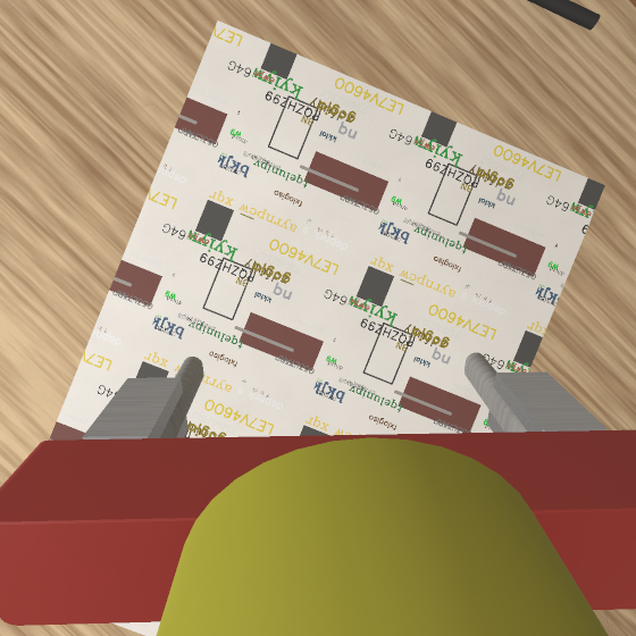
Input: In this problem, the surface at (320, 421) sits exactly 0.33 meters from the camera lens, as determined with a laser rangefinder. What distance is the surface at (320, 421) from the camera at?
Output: 0.33 meters
